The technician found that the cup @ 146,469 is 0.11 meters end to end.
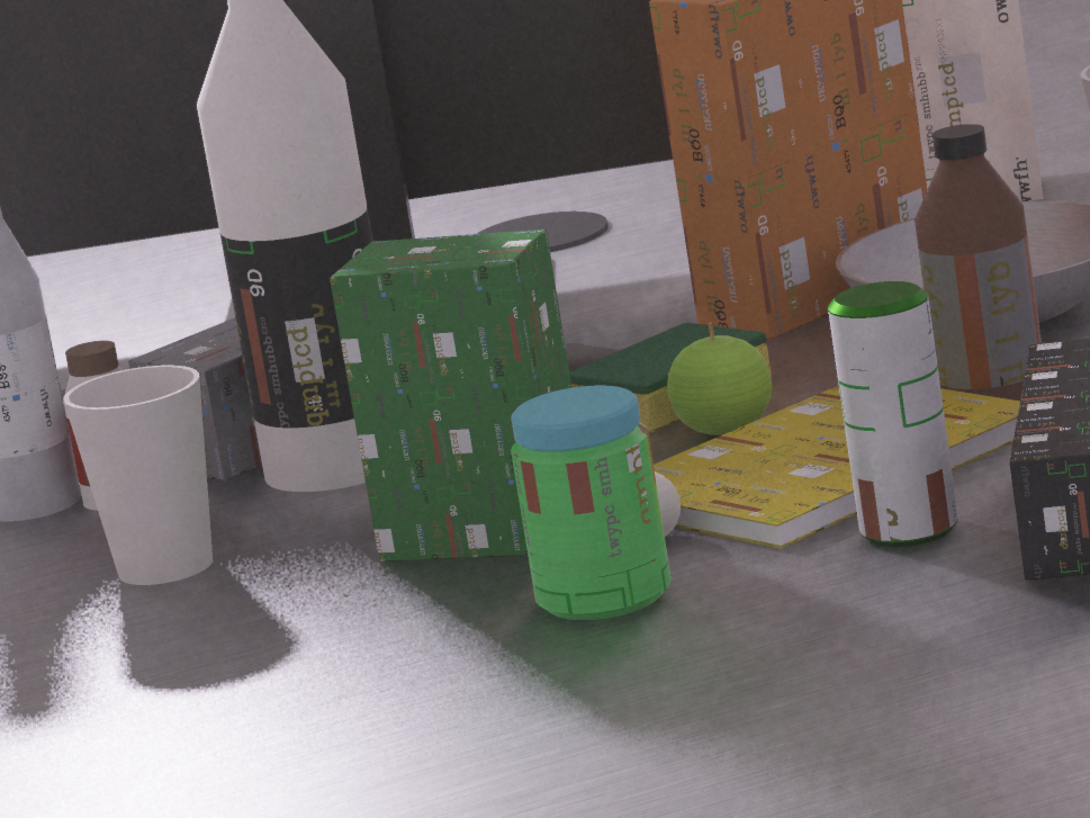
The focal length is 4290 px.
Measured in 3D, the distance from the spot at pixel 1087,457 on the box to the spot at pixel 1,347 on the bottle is 0.61 meters.
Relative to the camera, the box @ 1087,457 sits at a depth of 1.9 meters.
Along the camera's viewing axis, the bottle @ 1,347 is 2.21 meters out.
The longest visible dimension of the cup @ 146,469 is 0.11 meters.
